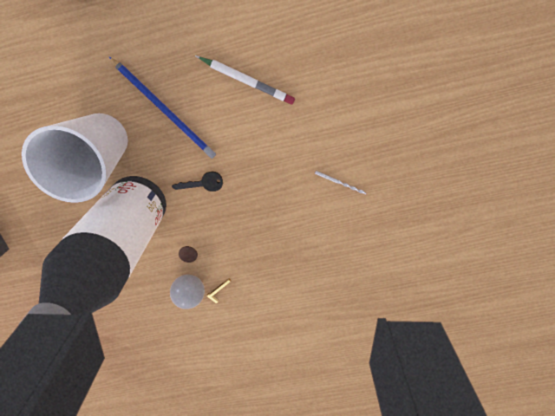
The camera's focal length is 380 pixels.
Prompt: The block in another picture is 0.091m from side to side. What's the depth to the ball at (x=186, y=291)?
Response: 0.43m

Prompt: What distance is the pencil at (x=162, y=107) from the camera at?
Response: 0.362m

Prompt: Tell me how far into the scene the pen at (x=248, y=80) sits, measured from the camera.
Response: 0.349m

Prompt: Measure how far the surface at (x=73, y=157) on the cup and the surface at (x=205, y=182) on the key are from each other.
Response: 0.127m

